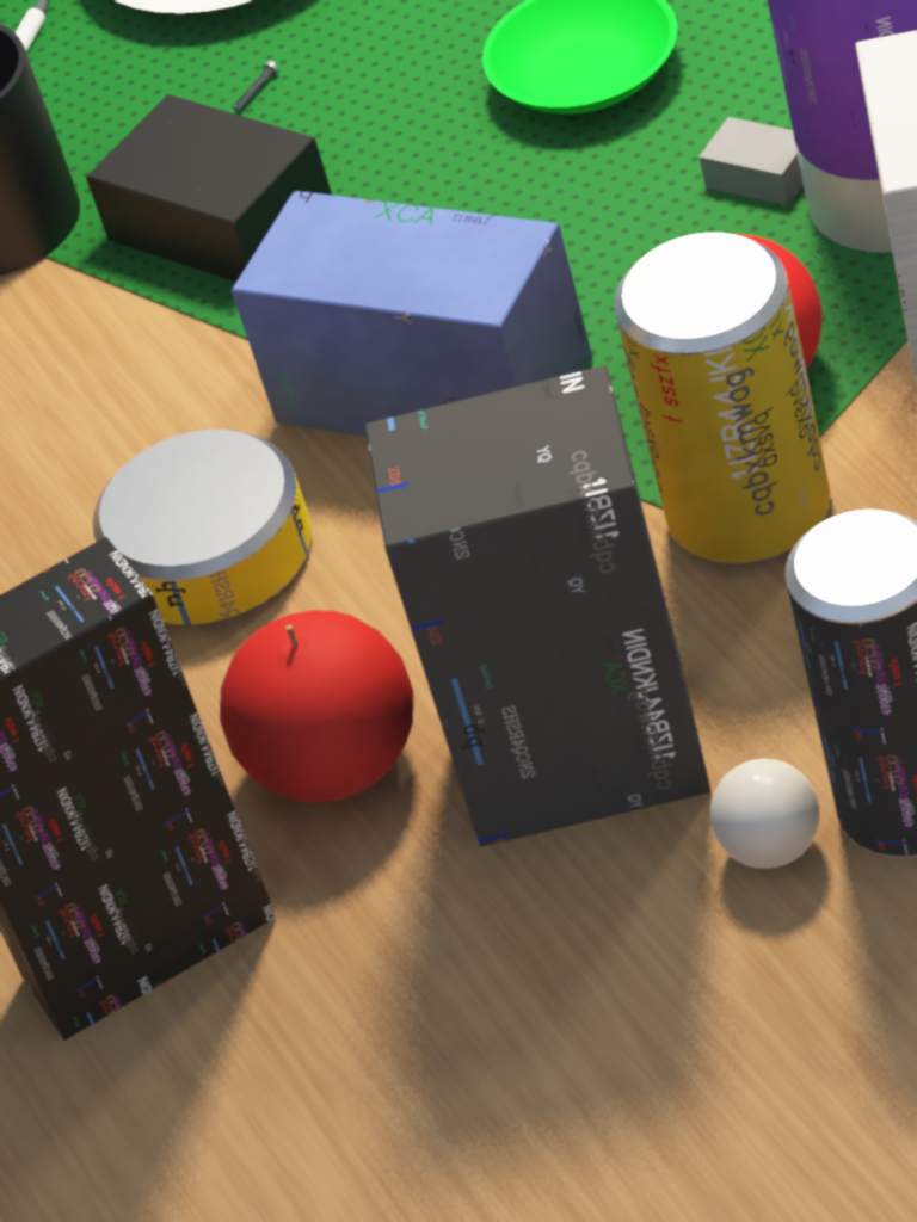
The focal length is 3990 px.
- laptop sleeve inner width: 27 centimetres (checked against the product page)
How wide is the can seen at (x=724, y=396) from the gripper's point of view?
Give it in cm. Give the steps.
Distance ≈ 152.5 cm
Opposite edges: (641, 415), (807, 381)
Size in pixels = √((807 − 641)² + (415 − 381)²) = 169 px
Real size = distance × size in pixels ÷ focal length = 152.5 × 169 ÷ 3990 = 6.5 cm
